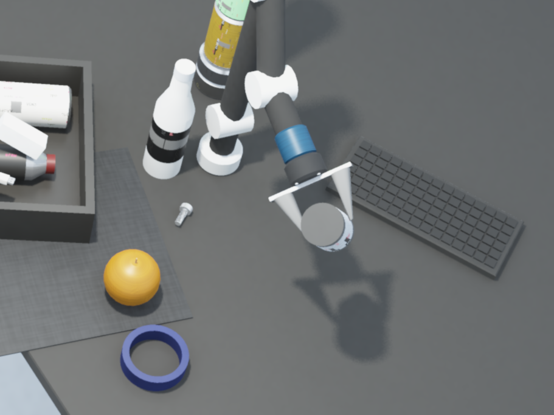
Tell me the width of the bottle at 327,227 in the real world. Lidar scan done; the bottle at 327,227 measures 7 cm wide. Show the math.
True size: about 7.0 cm (from the question)
There's nothing to calculate: the width is 7.0 cm.
